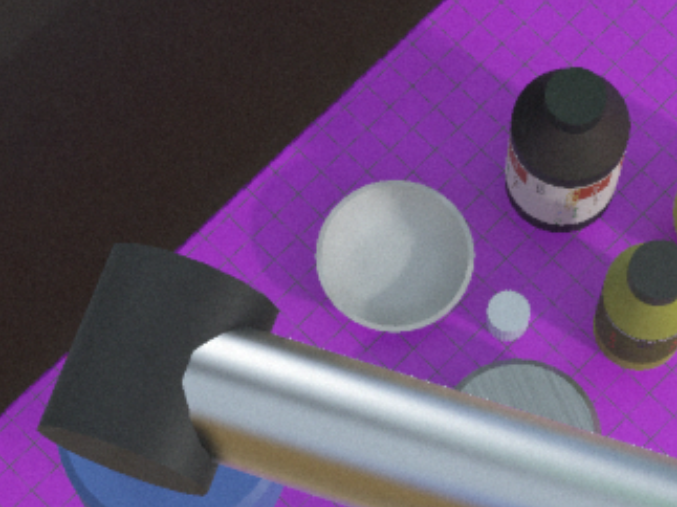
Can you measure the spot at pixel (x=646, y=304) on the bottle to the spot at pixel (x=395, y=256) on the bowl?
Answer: about 16.1 centimeters
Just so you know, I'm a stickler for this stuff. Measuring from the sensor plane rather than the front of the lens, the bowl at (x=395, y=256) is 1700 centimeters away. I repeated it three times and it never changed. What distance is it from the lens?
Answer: Roughly 112.6 centimeters. The 1700 centimeters figure must have the wrong number or unit.
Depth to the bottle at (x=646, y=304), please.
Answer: about 102 centimeters
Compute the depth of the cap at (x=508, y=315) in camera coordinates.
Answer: about 109.8 centimeters
